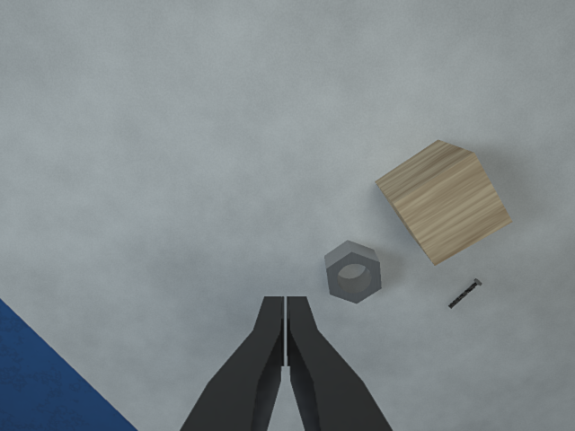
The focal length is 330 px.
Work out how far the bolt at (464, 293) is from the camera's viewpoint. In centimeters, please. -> 22 centimeters
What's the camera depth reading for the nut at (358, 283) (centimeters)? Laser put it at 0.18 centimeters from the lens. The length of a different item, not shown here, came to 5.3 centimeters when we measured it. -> It looks closer to 21.4 centimeters, so I'd double-check that 0.18 centimeters.
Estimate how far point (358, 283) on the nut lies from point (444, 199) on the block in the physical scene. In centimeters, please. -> 8.1 centimeters
